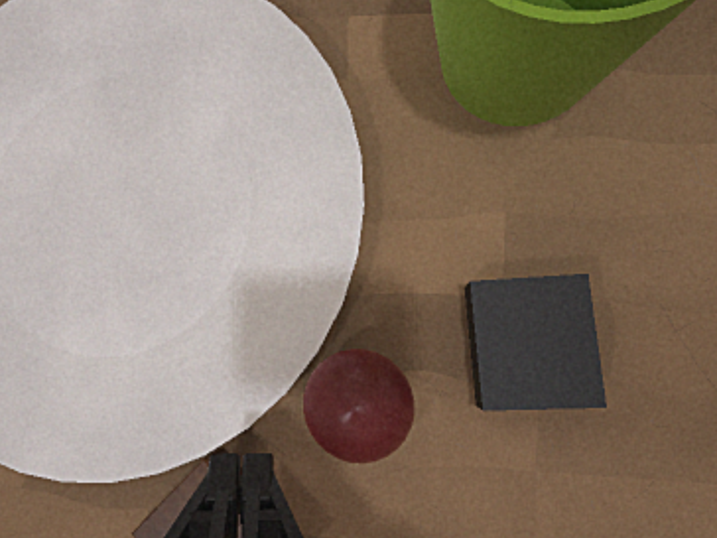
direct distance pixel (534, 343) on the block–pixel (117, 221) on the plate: 17cm
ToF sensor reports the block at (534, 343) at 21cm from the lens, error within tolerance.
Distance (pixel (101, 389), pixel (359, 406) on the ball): 11cm
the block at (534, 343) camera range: 21cm
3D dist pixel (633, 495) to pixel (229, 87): 21cm
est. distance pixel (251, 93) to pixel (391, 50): 6cm
